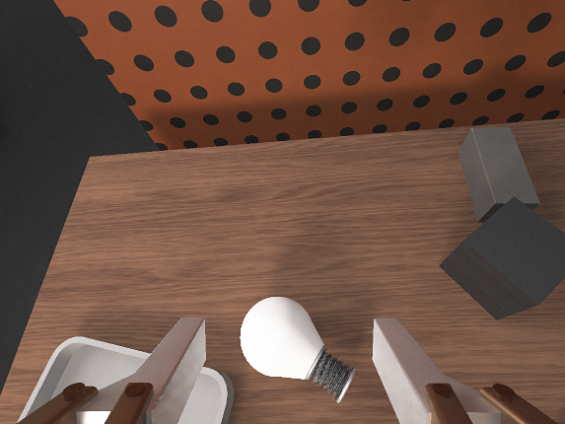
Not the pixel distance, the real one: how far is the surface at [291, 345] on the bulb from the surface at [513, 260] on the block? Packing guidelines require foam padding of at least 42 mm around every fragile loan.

159 mm or so.

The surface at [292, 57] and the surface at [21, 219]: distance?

I get 1562 mm.

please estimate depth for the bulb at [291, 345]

Looks like 208 mm.

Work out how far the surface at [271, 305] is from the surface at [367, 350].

It's about 87 mm.

